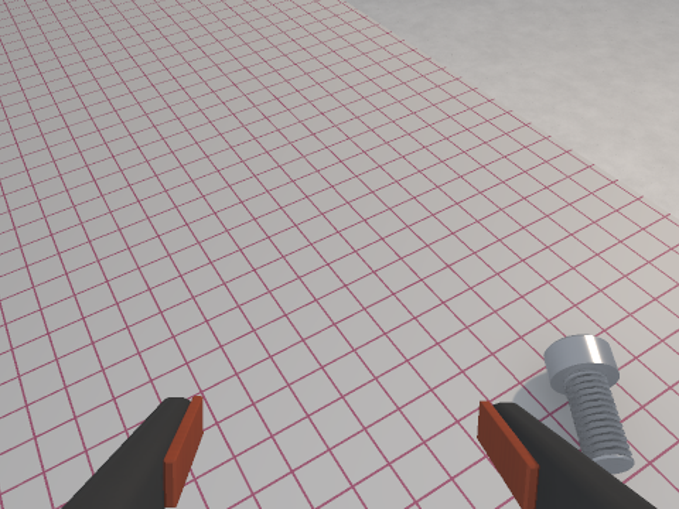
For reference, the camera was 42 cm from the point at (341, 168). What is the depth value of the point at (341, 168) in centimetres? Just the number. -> 42
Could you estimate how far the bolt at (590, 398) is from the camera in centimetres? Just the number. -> 26.9
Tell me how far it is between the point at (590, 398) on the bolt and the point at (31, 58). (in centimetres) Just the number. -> 55.7
